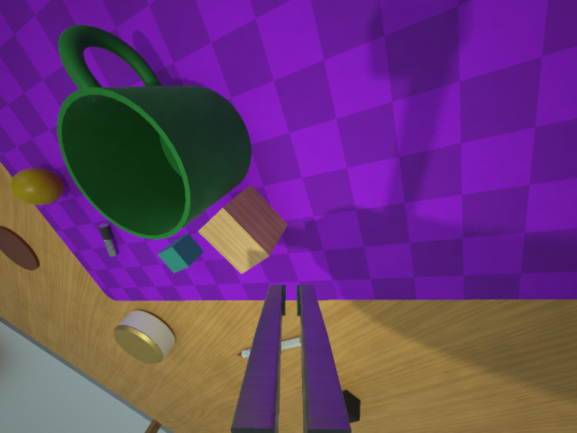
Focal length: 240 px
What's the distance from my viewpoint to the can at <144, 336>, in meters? Around 0.334m
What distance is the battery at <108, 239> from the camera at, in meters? Around 0.289m
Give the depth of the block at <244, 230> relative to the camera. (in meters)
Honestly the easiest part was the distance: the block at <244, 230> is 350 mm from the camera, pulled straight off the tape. 0.35m
